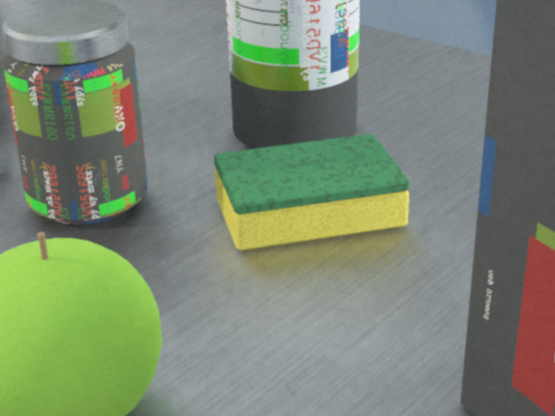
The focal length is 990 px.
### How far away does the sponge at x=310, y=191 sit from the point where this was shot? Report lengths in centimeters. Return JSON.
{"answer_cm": 47.9}

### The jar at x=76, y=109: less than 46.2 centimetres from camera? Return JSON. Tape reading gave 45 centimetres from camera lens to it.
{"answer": true}

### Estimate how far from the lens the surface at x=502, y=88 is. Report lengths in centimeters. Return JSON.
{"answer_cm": 29.8}

